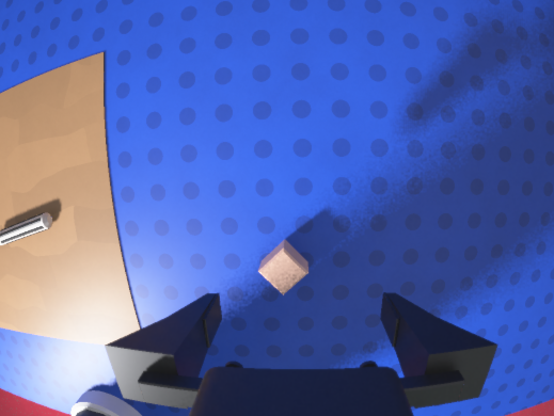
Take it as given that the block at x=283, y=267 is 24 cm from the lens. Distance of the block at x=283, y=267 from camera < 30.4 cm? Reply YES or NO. YES
